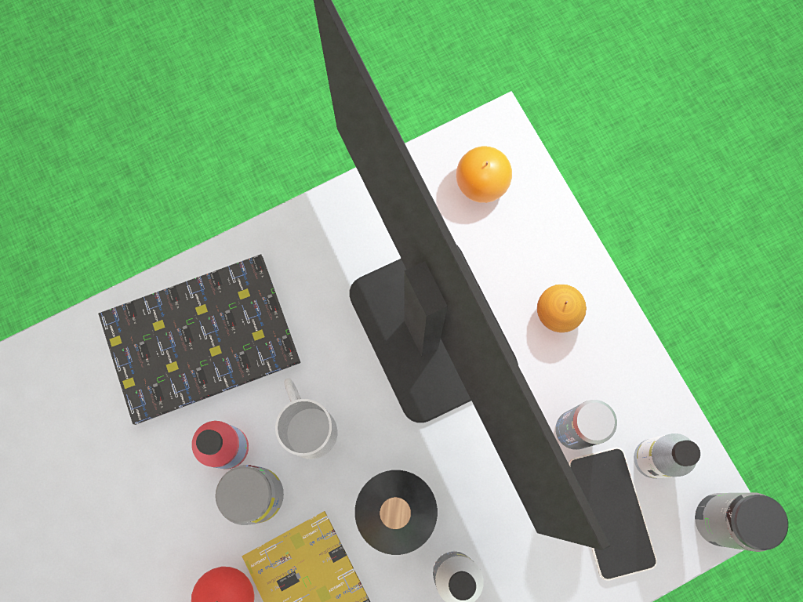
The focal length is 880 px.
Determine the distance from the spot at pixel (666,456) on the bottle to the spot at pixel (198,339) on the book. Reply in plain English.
Around 627 millimeters.
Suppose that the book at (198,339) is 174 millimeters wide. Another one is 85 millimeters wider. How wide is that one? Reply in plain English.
Going by the figure you gave, it's 259 millimeters.
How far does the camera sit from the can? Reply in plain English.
Depth: 1122 millimeters.
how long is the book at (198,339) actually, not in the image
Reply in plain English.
254 millimeters.
